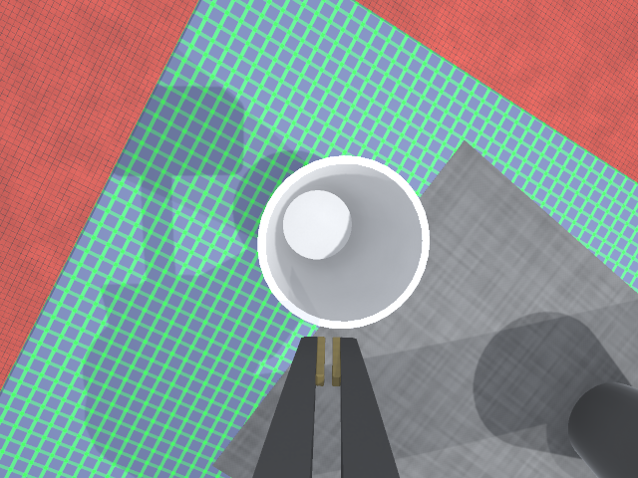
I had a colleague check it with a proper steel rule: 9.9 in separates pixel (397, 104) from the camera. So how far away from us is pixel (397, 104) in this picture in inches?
9.9 in from the camera.
